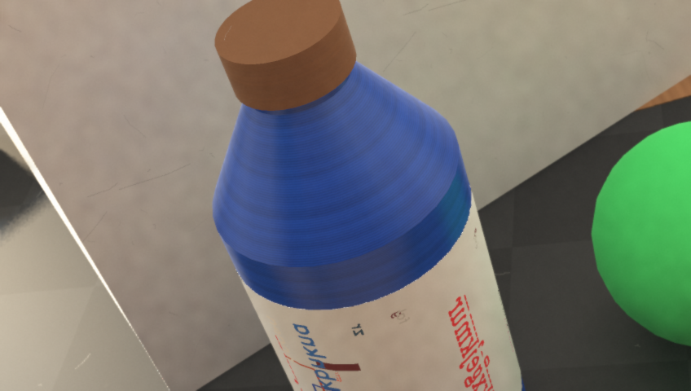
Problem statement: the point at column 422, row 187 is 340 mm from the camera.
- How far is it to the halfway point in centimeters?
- 17 centimetres
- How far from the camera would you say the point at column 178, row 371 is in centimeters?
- Approx. 49 centimetres
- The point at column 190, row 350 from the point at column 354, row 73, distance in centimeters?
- Approx. 19.5 centimetres
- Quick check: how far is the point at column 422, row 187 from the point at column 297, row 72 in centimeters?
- Approx. 5.4 centimetres
